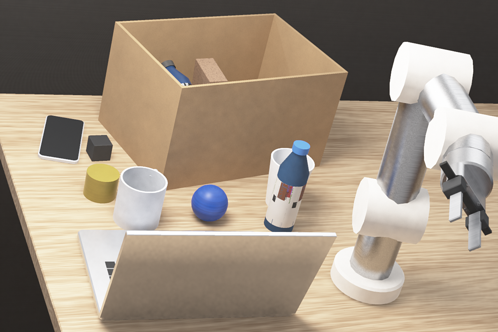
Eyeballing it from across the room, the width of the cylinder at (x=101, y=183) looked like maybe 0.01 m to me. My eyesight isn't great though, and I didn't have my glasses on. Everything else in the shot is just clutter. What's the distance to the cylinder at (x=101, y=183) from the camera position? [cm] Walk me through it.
Actual size ≈ 5.8 cm
Edge pixels: (84, 180), (117, 186)
Size in the image = √((117 − 84)² + (186 − 180)²) = 34 px
Focal length ≈ 1060 px
Depth = focal length × actual size / size in the image = 1060 × 5.8 / 34 = 180.8 cm
